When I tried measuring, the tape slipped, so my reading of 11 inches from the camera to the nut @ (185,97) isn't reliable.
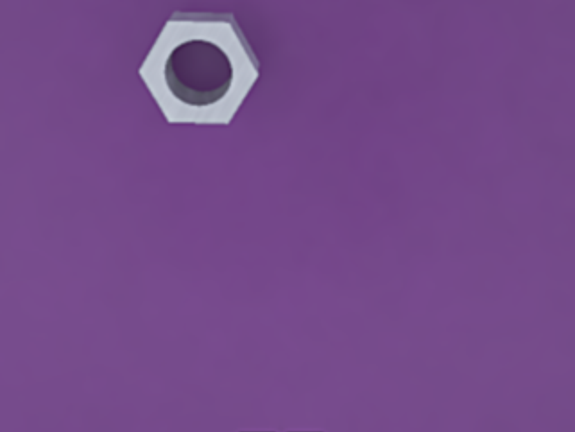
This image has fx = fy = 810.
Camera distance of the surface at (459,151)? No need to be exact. 5 inches.
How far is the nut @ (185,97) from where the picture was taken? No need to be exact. 5 inches.
